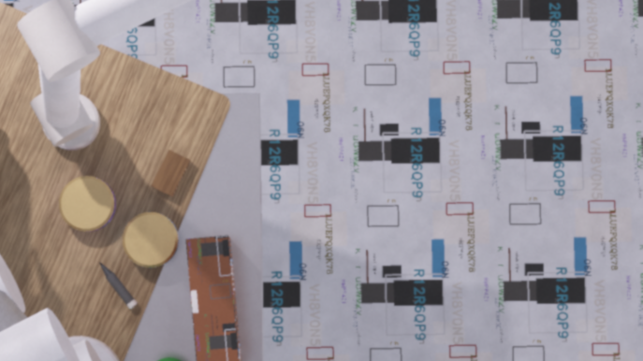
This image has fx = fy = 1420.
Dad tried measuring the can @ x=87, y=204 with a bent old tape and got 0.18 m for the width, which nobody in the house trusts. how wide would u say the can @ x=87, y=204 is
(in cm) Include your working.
Distance from the camera ≈ 215.9 cm
Edge pixels: (59, 203), (115, 203)
Span in pixels = 115 − 59 = 56 px
Physical span = distance from the camera × span in pixels ÷ focal length = 215.9 × 56 ÷ 1420 = 8.5 cm
